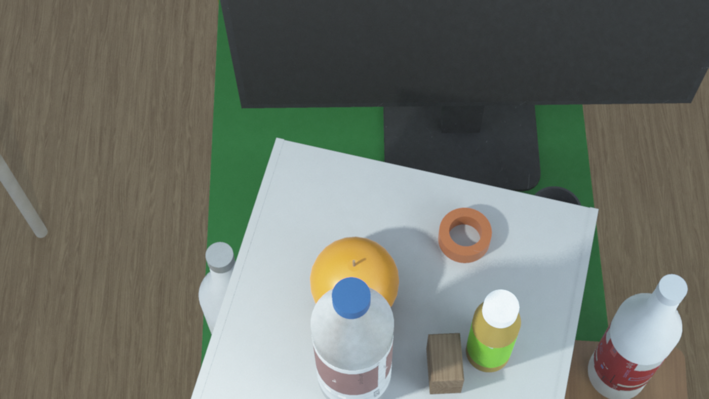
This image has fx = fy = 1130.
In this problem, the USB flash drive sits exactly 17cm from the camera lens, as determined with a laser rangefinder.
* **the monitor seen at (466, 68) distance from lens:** 144.8cm
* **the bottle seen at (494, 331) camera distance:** 97cm
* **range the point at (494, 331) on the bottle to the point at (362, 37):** 53cm
